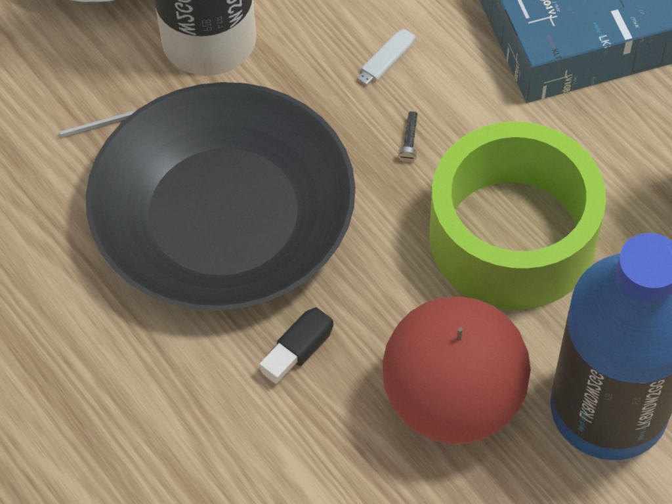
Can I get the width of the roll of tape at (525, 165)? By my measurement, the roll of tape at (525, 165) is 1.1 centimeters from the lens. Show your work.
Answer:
1.1 centimeters can't be right, so I'll go by the picture.
Depth ≈ 94.3 cm
Endpoints: (430, 210), (602, 221)
Apparent size = √((602 − 430)² + (221 − 210)²) = 172 px
Focal length ≈ 1690 px
True size = depth × apparent size / focal length = 94.3 × 172 / 1690 = 9.6 cm
